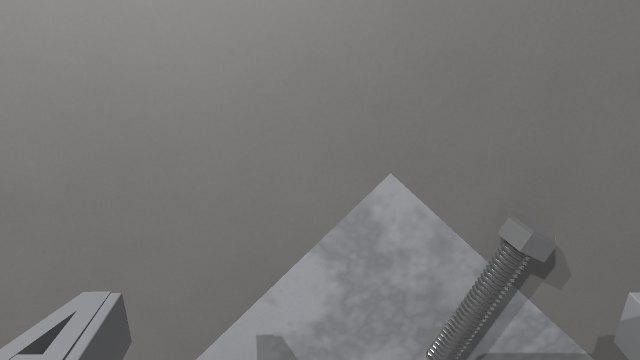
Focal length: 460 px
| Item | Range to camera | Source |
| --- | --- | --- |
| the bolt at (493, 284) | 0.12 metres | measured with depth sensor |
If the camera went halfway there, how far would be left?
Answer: 0.06 metres
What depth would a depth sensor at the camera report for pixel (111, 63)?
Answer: Roughly 0.108 metres
